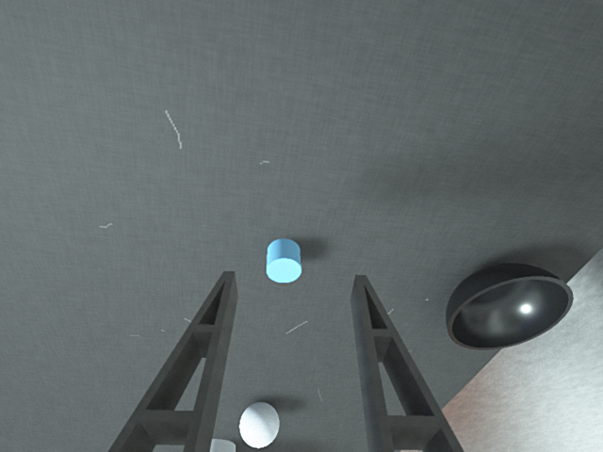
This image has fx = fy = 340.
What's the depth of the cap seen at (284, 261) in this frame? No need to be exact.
20 centimetres
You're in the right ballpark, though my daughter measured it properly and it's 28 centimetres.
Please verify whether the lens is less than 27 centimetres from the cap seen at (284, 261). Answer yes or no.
No
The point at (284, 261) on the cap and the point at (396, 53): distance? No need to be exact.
17 centimetres
